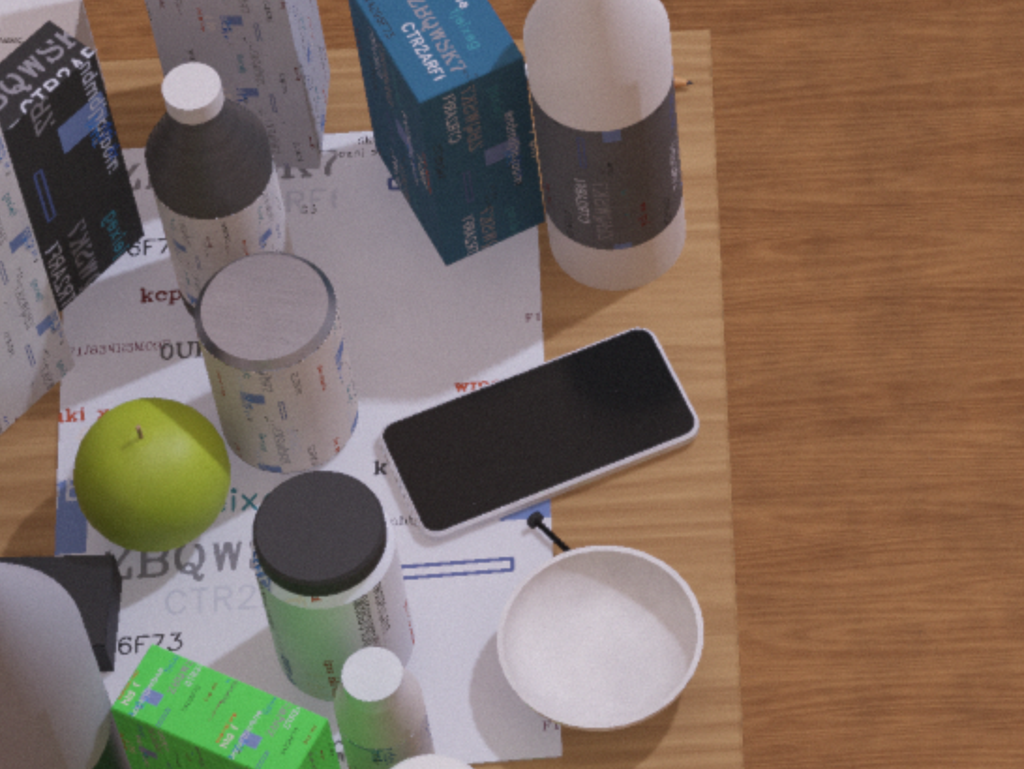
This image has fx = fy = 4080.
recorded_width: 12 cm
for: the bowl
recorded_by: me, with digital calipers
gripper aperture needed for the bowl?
12 cm
